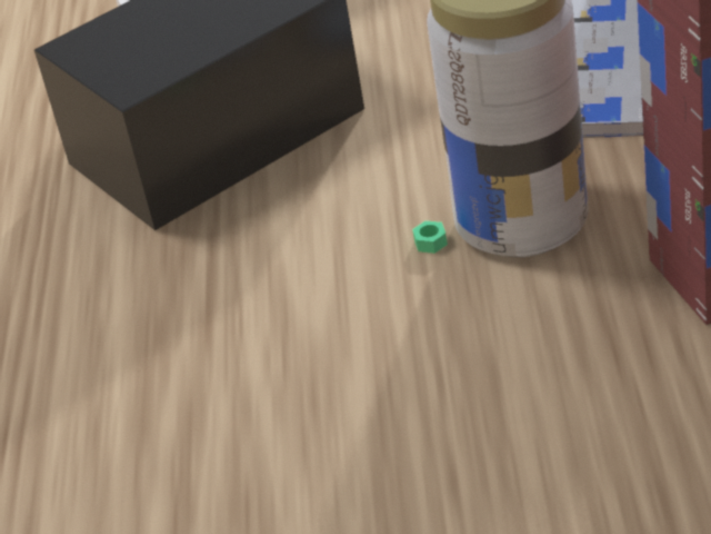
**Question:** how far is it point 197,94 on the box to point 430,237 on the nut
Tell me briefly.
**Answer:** About 149 millimeters, straight-line.

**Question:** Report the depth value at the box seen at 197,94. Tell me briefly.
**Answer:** I'd say 946 millimeters.

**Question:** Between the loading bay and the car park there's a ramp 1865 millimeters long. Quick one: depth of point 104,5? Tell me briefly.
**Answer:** Somewhere near 1169 millimeters.

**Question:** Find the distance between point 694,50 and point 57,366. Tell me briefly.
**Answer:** ~359 millimeters

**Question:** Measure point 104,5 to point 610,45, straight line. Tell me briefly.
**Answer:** About 347 millimeters.

